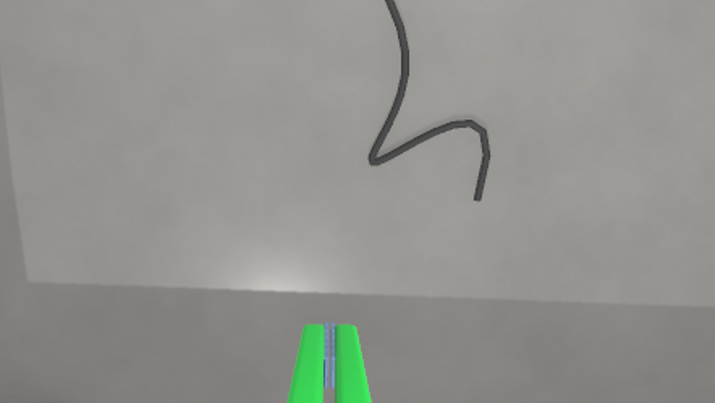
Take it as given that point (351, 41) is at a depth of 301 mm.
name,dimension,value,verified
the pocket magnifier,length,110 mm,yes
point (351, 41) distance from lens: 301 mm
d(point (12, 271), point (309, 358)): 281 mm
